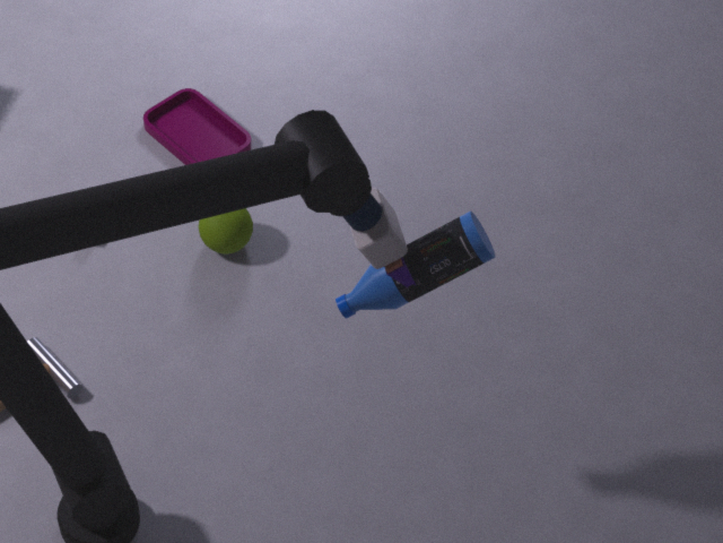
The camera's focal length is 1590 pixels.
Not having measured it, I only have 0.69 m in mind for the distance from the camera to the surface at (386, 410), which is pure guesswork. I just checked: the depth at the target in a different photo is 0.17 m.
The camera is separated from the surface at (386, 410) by 2.29 m.
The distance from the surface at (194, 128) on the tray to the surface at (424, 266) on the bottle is 0.75 m.
